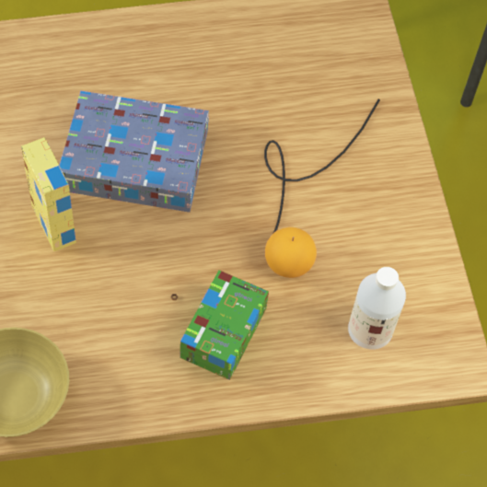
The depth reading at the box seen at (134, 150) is 1.99 meters.
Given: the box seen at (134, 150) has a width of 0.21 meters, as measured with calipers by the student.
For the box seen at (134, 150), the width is 0.21 meters.
